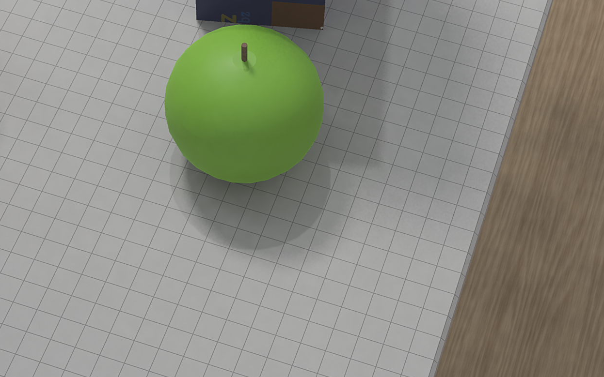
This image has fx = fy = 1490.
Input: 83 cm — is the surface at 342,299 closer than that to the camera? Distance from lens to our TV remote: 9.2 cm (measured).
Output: Yes.
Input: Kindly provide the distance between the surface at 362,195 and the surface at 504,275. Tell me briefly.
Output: Looks like 83.8 cm.
